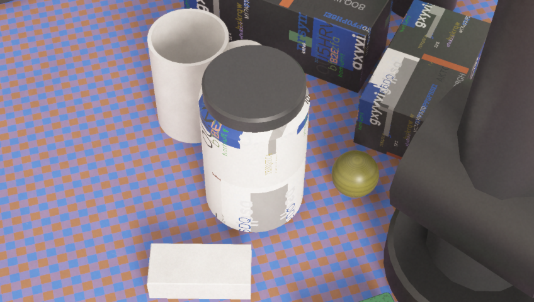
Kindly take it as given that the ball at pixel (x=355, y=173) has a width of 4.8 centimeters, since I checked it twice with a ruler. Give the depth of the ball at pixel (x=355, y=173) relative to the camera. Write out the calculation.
Actual size = 4.8 cm (as stated)
Endpoints: (338, 157), (371, 190)
Apparent size = √((371 − 338)² + (190 − 157)²) = 47 px
Focal length ≈ 880 px
Depth = focal length × actual size / apparent size = 880 × 4.8 / 47 = 89.9 cm
